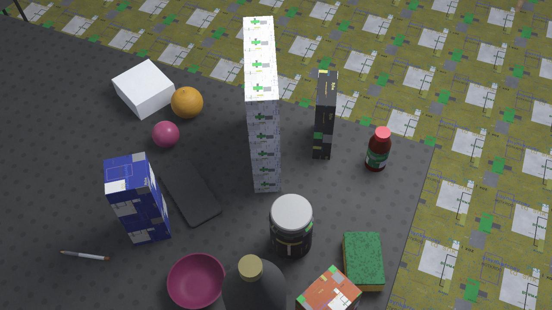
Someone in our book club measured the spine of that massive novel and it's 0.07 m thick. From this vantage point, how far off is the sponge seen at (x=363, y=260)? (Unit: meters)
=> 0.911 meters.
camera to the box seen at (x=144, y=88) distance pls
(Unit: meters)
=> 1.14 meters.
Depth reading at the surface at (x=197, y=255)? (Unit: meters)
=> 0.934 meters.
